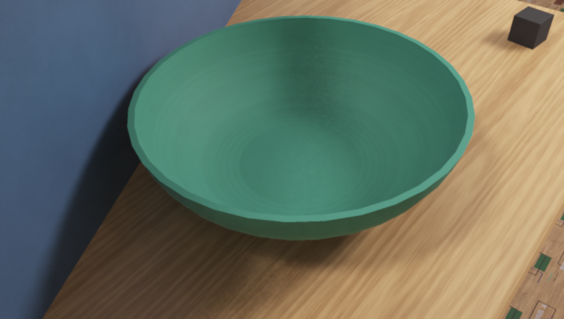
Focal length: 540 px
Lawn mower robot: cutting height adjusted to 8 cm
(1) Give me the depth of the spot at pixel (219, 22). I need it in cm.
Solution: 38.6
